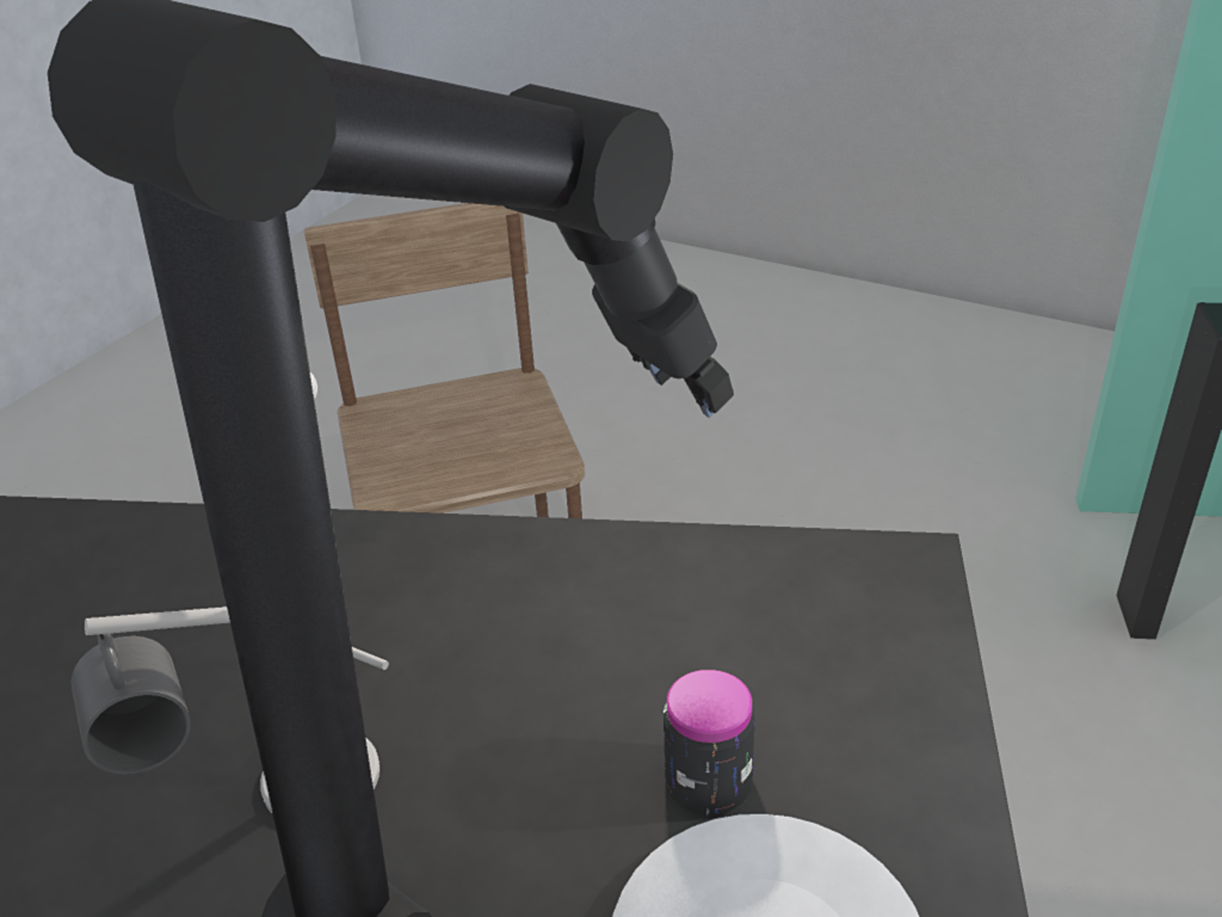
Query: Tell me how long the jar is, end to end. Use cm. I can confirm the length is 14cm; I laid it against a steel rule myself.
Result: The stated value is 14cm.
